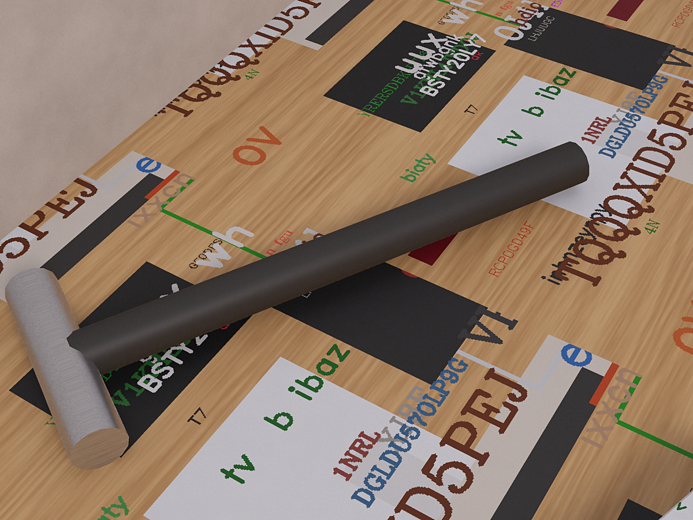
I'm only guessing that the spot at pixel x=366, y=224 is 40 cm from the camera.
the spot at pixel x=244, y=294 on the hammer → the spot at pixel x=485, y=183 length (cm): 15
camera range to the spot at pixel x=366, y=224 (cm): 53
